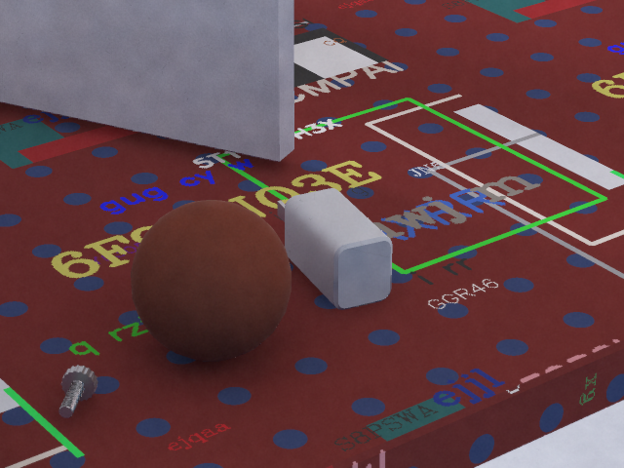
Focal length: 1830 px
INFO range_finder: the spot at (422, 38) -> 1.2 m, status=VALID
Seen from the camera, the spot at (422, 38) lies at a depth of 1.2 m.
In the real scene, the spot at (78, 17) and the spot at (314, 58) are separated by 0.188 m, point to point.
